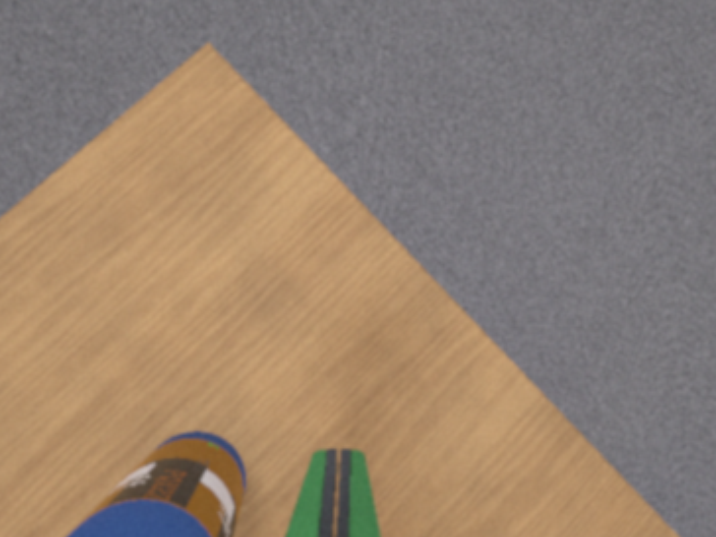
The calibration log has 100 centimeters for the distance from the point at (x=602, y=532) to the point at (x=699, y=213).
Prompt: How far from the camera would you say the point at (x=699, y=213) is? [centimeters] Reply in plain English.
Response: The depth is 96.6 centimeters.

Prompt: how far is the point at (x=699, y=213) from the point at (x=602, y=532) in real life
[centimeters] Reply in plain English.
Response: No need to estimate: it's 100 centimeters.

